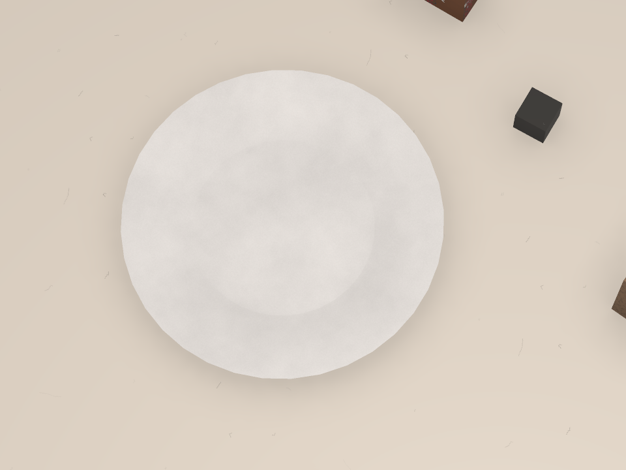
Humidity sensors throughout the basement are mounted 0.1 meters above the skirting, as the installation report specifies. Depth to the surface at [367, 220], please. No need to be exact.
Somewhere near 1.4 meters.
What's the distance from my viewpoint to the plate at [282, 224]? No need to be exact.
About 1.4 meters.
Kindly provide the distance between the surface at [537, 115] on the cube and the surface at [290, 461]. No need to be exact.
Approximately 0.3 meters.
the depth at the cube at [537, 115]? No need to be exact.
Maybe 1.4 meters.
